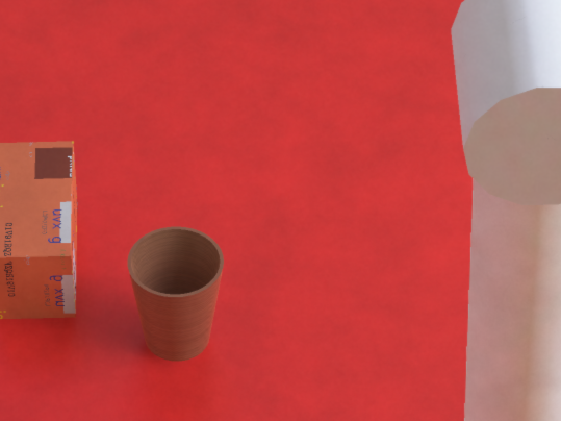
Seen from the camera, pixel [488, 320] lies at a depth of 1.23 m.
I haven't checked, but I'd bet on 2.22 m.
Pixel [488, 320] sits 1.23 m from the camera.
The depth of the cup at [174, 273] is 1.81 m.
